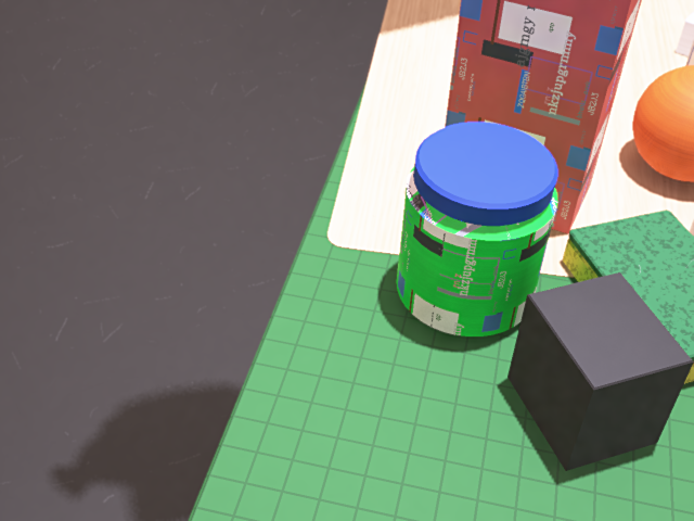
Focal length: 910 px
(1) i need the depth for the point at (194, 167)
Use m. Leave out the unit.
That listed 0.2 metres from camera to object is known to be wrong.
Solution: 1.871
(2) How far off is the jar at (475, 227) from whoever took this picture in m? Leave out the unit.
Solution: 0.467
